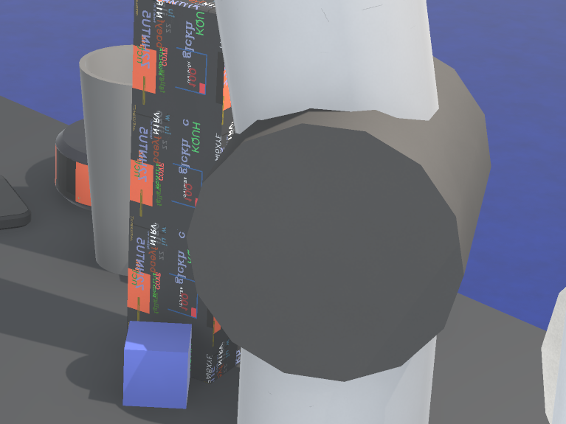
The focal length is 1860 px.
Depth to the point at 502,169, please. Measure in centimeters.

312.4 cm.

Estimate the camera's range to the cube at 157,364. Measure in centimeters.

87 cm.

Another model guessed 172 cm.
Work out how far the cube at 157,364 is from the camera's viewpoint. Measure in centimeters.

87 cm.

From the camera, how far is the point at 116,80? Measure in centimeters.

101.8 cm.

